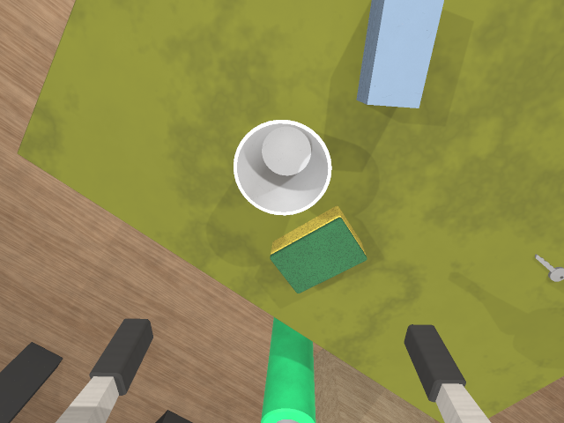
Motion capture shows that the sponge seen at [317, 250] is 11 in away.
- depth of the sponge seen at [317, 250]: 11 in
